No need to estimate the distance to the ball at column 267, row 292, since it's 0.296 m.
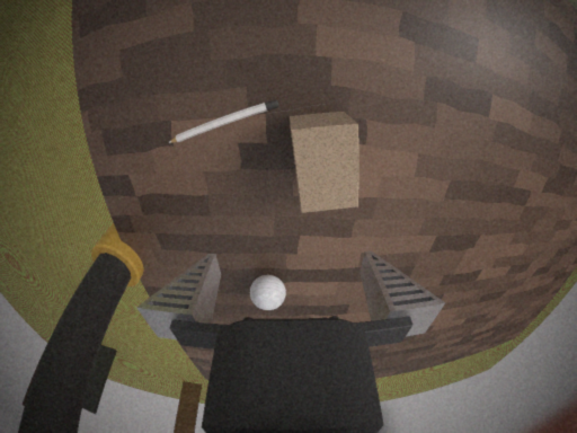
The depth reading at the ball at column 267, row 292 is 0.296 m.
